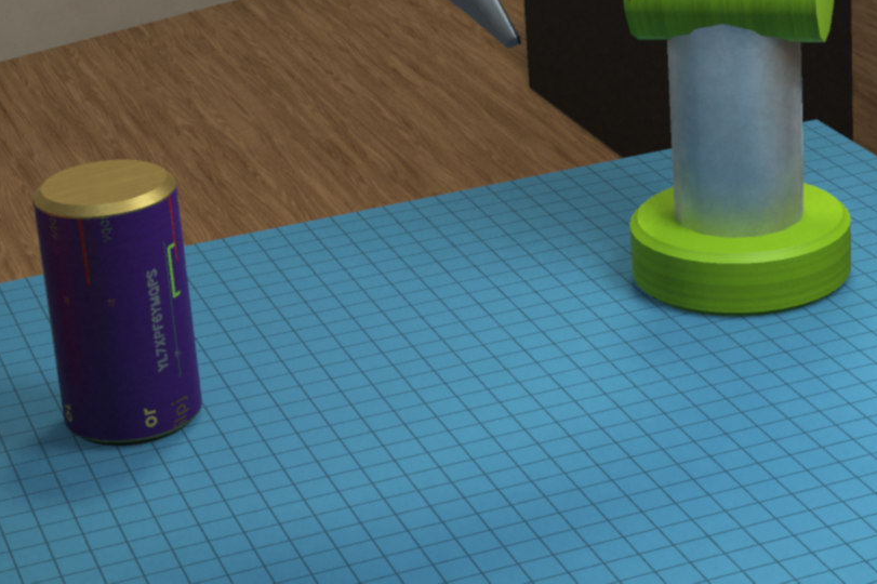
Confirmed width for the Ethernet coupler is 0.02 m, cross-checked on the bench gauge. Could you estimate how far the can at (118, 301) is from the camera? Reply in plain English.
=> 1.096 m.
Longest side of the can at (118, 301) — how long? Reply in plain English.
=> It comes to about 0.134 m.
